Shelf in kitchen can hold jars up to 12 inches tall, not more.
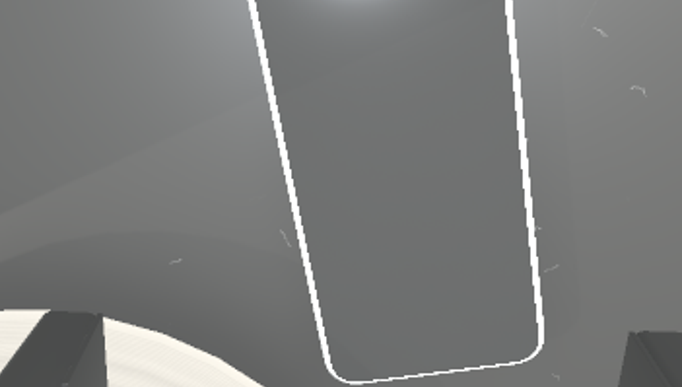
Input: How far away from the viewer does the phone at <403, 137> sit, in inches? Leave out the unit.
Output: 7.8
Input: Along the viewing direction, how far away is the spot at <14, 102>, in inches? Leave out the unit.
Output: 8
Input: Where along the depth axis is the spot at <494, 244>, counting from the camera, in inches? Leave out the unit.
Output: 8.4
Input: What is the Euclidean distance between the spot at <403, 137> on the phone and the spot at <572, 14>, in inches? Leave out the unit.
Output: 2.3
